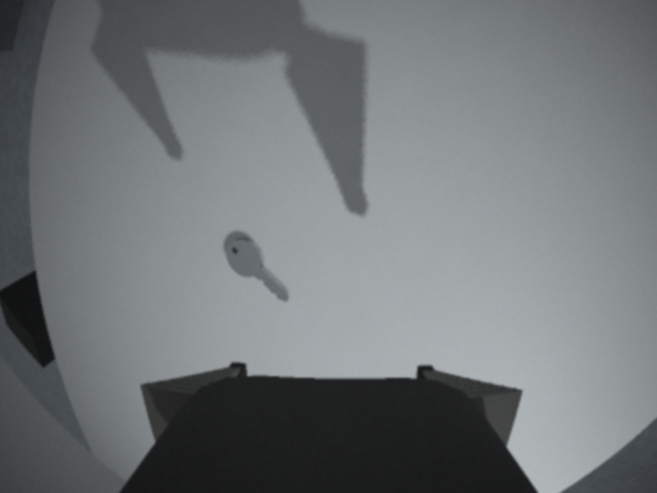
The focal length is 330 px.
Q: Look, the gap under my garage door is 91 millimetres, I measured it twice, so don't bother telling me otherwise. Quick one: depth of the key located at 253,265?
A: ~180 millimetres
